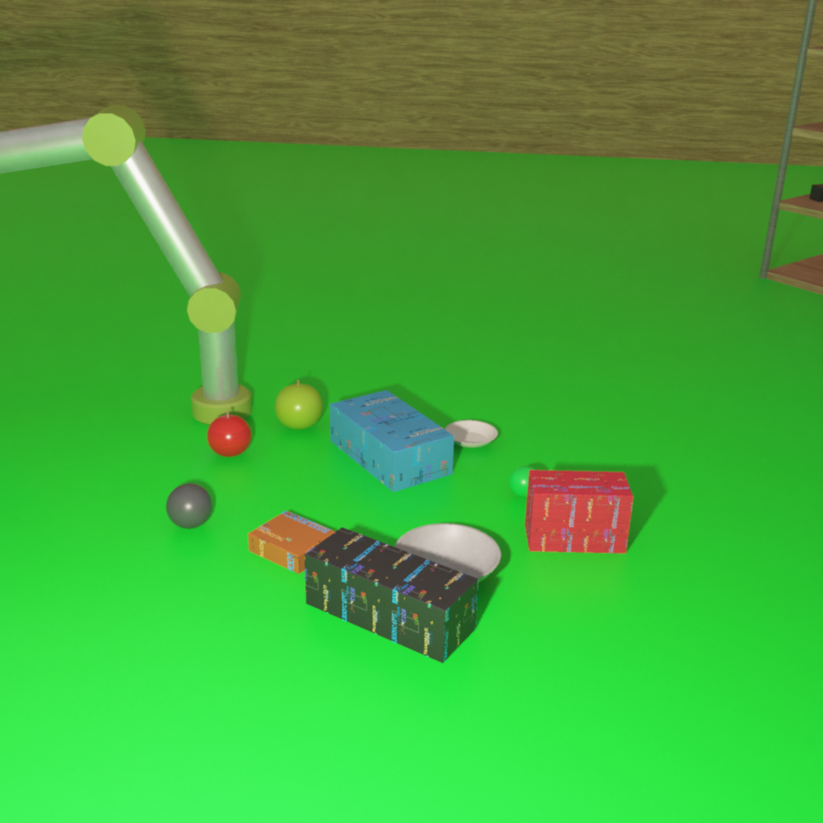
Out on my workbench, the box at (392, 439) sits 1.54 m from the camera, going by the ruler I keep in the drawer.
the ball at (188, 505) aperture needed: 0.06 m
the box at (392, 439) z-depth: 1.54 m
